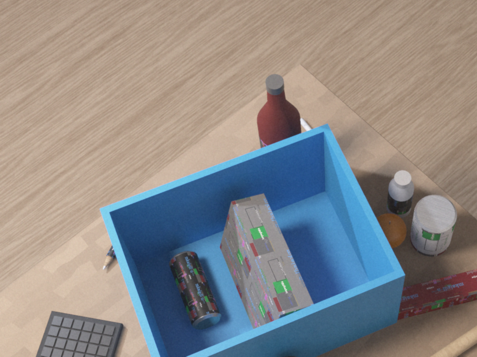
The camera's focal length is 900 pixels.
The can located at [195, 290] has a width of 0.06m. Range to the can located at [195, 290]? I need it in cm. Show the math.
Real size = 6.0 cm (your figure)
Endpoints: (180, 295), (208, 284)
Size in the image = sqrt((208 - 180)^2 + (295 - 284)^2) = 30 px
Distance from the camera = focal length * real size / size in the image = 900 * 6.0 / 30 = 180.0 cm
